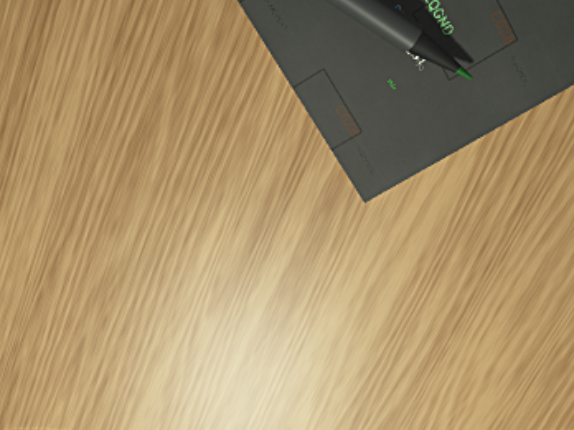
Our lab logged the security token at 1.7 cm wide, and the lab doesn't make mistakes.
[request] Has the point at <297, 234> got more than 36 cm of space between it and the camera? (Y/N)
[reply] Y
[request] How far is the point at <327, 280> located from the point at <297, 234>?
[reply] ~4.1 cm
